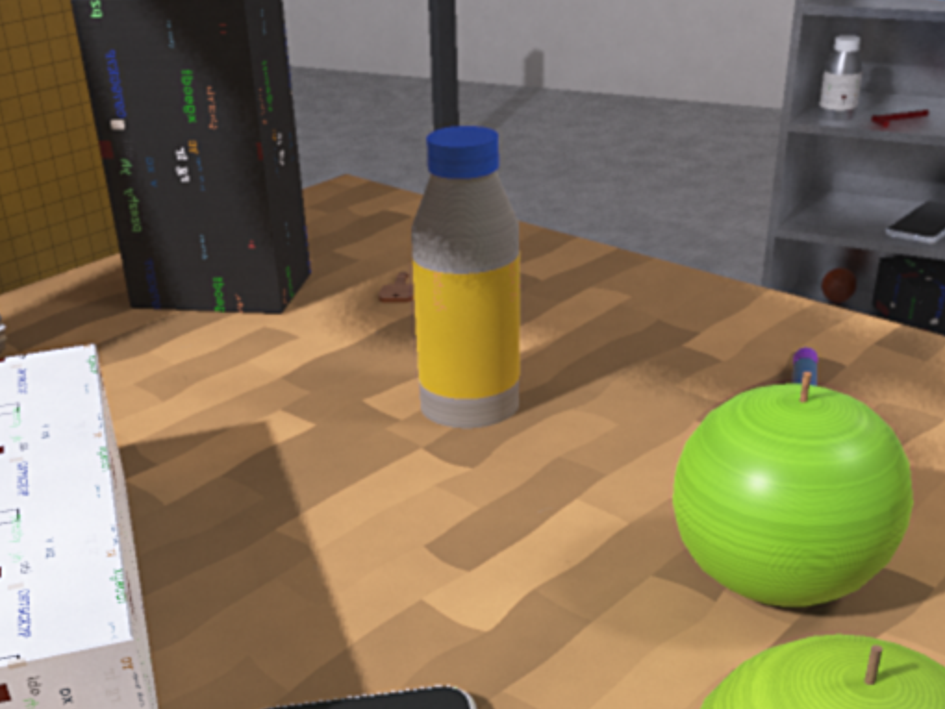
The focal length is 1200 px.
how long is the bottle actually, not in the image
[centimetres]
Roughly 12.9 centimetres at its longest.

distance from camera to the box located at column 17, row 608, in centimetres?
I'd say 34.3 centimetres.

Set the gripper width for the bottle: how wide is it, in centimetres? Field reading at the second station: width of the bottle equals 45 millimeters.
No need to estimate: it's 4.5 centimetres.

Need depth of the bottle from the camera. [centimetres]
The depth is 51.3 centimetres.

